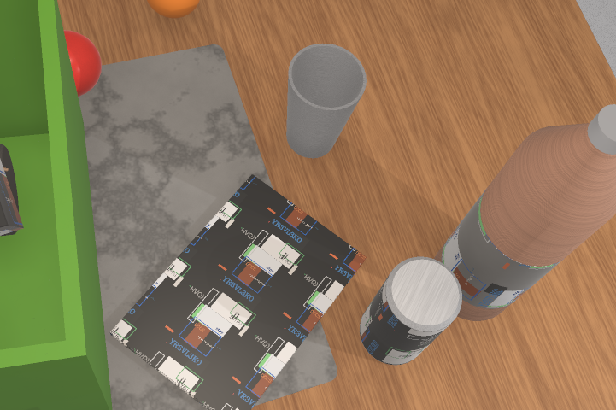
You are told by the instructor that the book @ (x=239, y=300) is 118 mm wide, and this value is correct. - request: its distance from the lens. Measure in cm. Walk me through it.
Physical size ≈ 11.8 cm (your figure)
Endpoints: (181, 252), (301, 344)
Size in pixels = √((301 − 181)² + (344 − 252)²) = 151 px
Focal length ≈ 820 px
Depth = focal length × physical size ÷ size in pixels = 820 × 11.8 ÷ 151 = 64.1 cm
